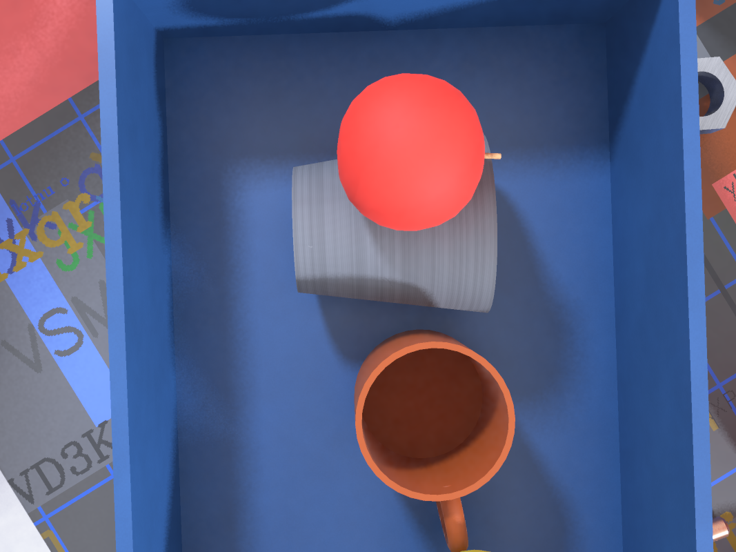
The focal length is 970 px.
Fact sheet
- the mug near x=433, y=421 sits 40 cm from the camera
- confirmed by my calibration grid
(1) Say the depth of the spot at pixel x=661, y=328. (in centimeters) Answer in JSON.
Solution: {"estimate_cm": 34.4}
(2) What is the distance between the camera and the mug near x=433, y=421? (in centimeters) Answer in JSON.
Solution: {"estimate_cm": 40}
